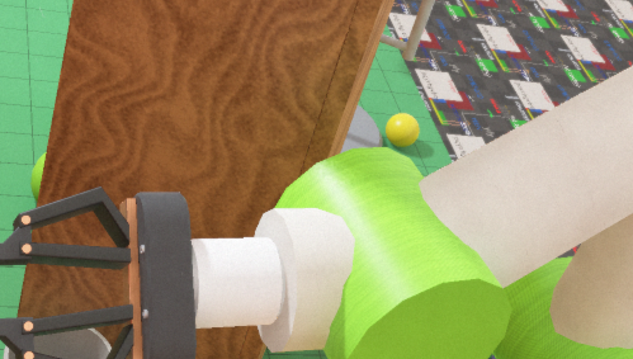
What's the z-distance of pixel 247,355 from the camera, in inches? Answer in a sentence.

In camera coordinates, pixel 247,355 has a depth of 36.3 inches.

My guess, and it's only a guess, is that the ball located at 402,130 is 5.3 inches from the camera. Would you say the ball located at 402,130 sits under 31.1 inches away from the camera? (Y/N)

N

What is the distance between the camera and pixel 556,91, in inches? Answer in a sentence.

Measured from the camera, pixel 556,91 is 122.5 inches away.

